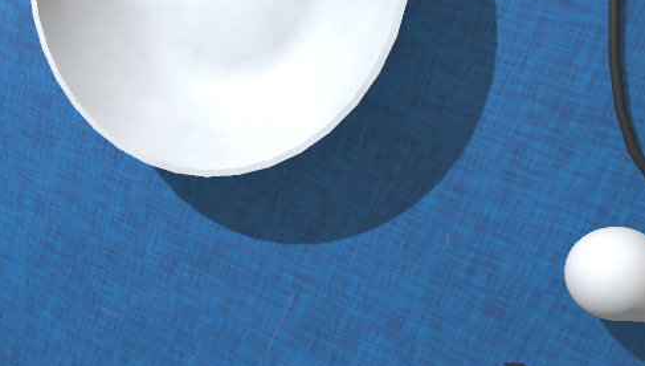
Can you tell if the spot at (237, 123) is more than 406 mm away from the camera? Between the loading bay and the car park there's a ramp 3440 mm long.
No.
